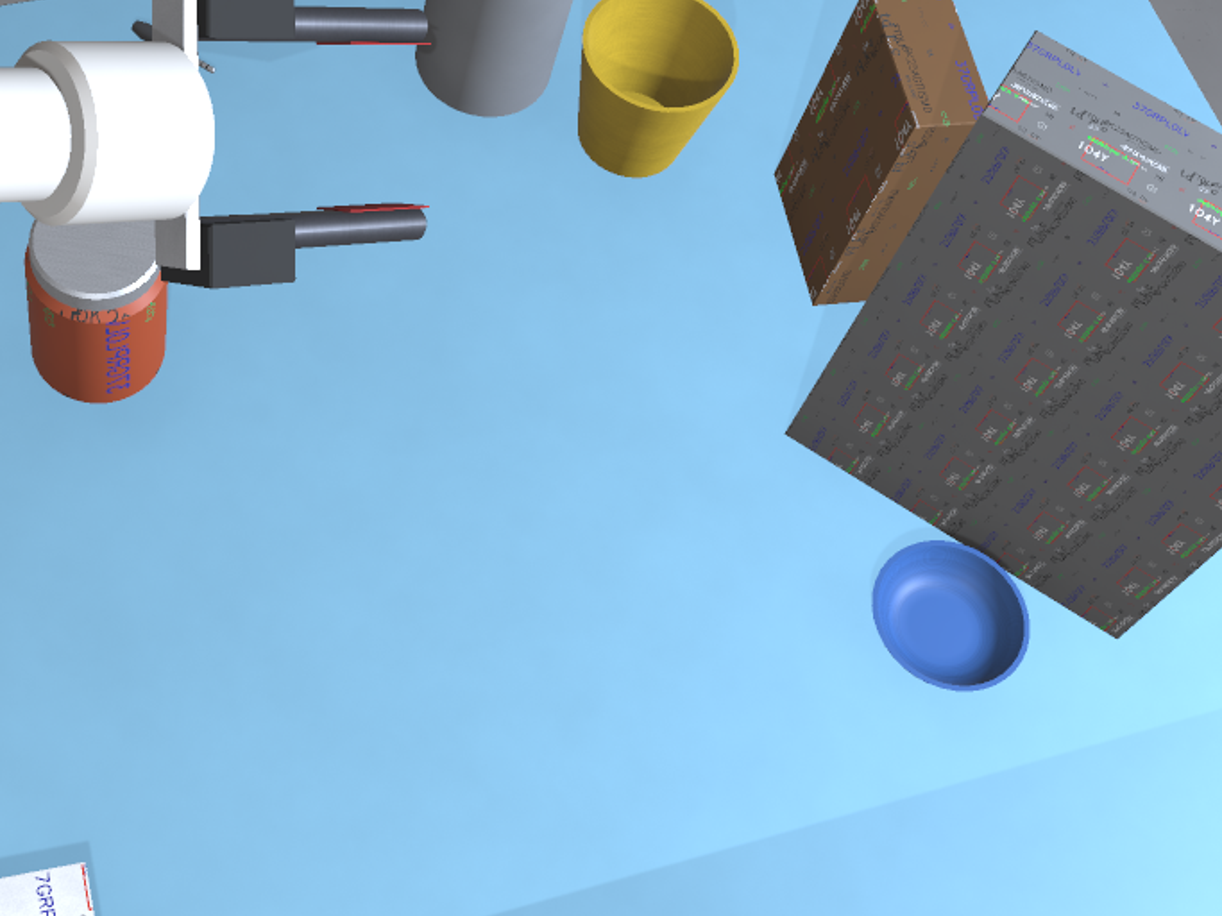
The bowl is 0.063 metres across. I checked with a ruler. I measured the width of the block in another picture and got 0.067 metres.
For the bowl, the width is 0.063 metres.
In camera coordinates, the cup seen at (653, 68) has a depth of 0.899 metres.
